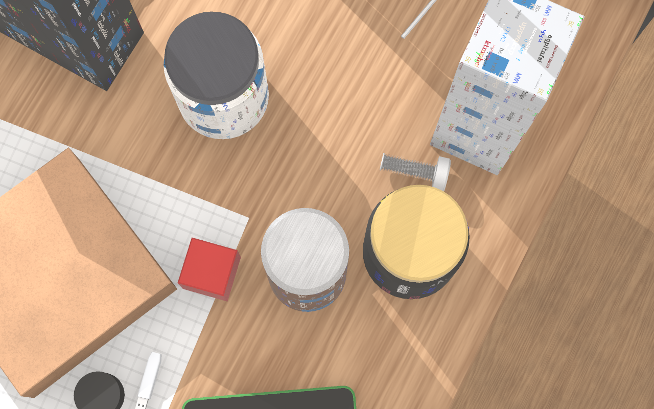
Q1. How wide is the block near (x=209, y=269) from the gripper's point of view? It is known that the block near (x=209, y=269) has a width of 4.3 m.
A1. About 4.3 cm, going by the photo. Is 4.3 m a typo?

